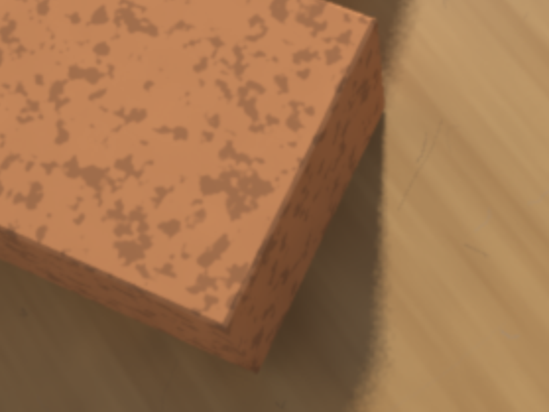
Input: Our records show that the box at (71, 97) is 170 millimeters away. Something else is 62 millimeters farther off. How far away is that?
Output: 232 millimeters
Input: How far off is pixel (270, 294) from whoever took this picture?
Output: 173 millimeters
